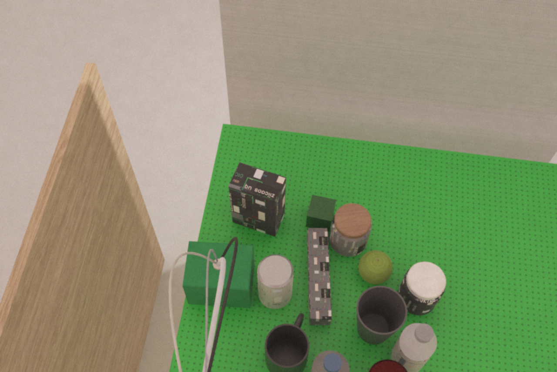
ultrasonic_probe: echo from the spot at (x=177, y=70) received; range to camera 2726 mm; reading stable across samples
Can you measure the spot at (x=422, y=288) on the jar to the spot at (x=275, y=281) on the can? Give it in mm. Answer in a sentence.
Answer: It comes to 271 mm.
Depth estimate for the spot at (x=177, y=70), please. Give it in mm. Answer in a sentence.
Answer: The depth is 2726 mm.
